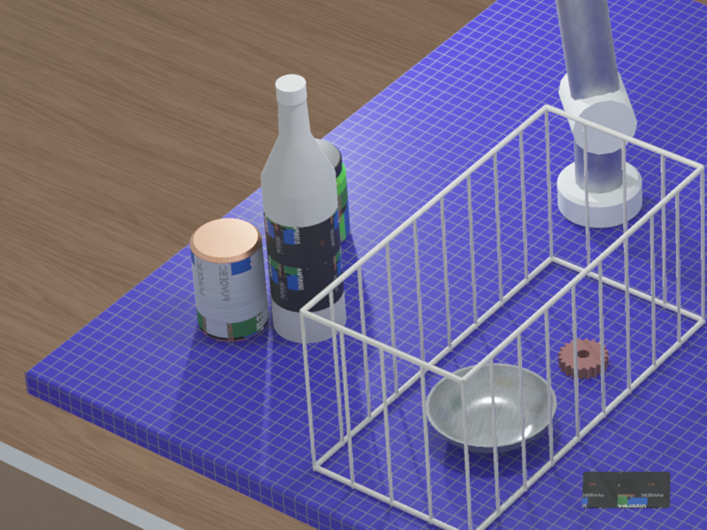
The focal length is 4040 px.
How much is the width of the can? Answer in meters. 0.07
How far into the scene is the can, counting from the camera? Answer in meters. 4.12
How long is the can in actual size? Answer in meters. 0.13
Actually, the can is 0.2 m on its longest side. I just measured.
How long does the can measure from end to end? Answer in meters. 0.2
